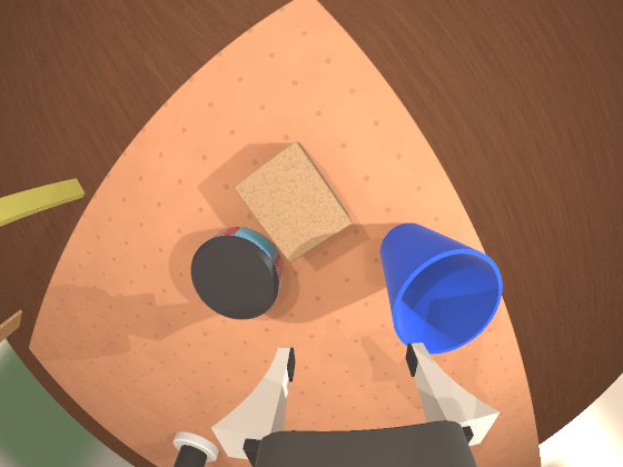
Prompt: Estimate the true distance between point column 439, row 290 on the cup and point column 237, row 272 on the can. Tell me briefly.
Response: ~17.7 cm

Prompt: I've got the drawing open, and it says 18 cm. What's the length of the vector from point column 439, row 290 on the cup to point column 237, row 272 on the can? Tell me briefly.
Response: It comes to 18 cm.

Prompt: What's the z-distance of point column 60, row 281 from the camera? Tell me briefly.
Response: 29.6 cm from the camera.

